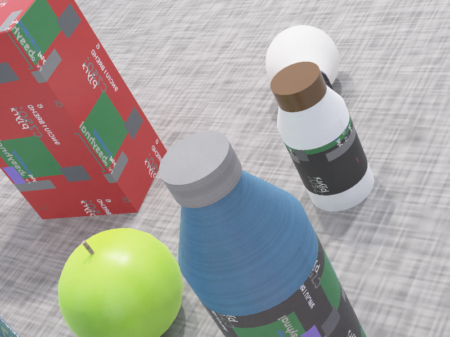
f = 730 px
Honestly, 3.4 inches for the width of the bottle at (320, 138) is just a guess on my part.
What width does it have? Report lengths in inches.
1.6

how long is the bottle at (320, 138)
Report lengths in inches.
3.9

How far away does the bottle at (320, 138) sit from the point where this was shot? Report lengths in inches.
16.5

